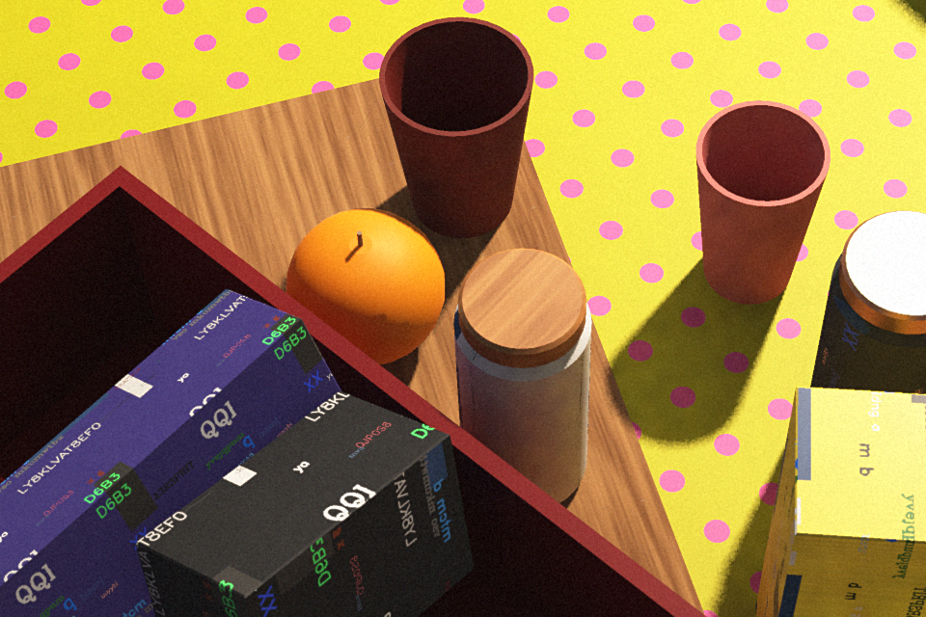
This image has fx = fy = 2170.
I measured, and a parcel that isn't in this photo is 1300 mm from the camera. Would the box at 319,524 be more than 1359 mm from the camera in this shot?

Nope.

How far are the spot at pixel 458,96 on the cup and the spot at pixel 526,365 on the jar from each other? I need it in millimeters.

247 mm.

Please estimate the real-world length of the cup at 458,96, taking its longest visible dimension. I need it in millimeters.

119 mm.

